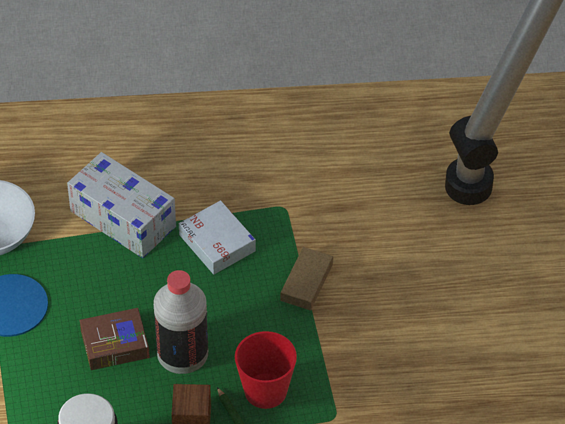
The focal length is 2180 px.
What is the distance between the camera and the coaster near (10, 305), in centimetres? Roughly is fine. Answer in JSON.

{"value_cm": 303}

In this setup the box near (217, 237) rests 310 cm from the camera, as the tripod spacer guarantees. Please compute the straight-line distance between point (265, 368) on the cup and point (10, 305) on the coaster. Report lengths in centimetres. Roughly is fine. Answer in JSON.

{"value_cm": 38}

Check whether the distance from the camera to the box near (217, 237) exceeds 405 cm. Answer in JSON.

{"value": false}

